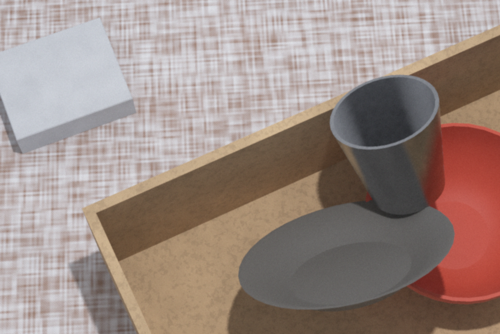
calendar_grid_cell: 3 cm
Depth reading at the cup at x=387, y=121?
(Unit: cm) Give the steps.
Real size ≈ 7.9 cm
Edges: (341, 148), (441, 141)
Size in the image = √((441 - 341)² + (148 - 141)²) = 100 px
Focal length ≈ 1280 px
Distance = focal length · real size / size in the image = 1280 · 7.9 / 100 = 101.1 cm
